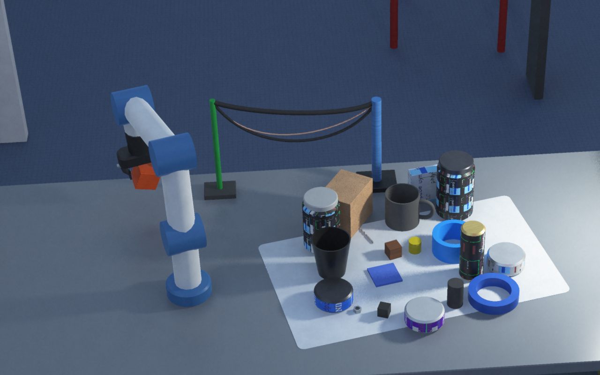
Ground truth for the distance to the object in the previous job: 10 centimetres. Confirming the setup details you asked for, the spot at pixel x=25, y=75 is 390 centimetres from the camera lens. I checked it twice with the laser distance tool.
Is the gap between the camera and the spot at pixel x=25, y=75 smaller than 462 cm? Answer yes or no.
Yes.
